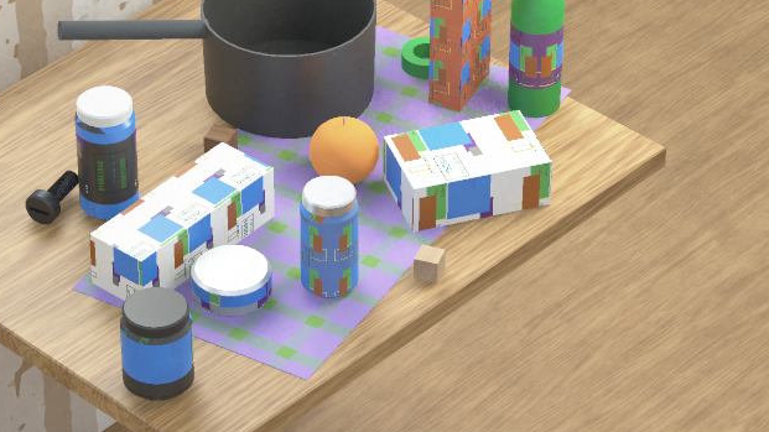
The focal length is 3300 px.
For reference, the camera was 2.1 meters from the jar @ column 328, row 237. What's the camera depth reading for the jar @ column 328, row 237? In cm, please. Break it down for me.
Distance from the camera: about 210.0 cm (given)
No estimate is needed, so the answer is 210.0 cm.
